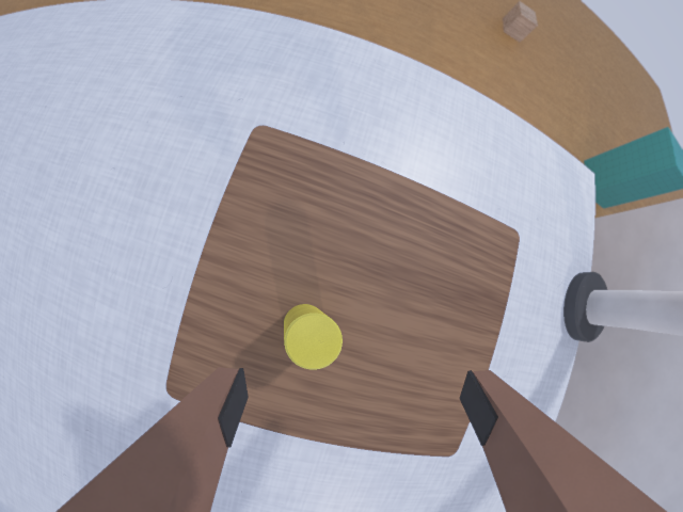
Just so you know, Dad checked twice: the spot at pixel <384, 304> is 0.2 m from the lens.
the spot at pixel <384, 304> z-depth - 0.2 m
